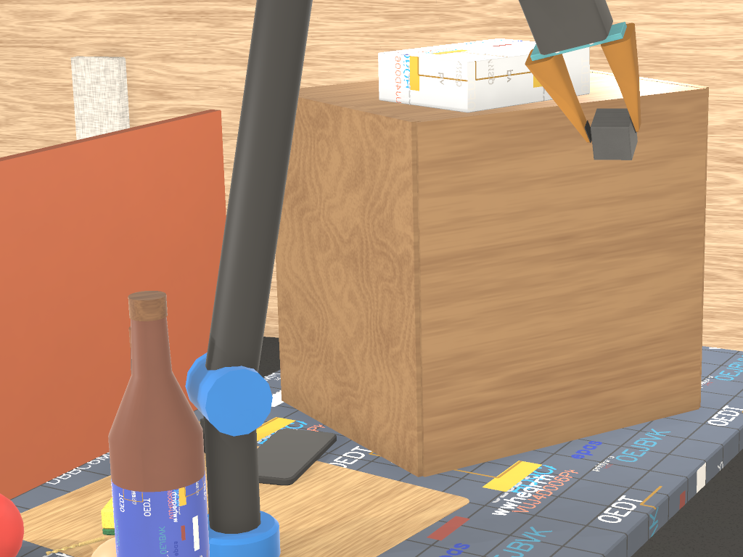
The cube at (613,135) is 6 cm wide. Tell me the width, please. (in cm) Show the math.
Physical size: about 6.0 cm, as given
There's nothing to calculate: the width is 6.0 cm.
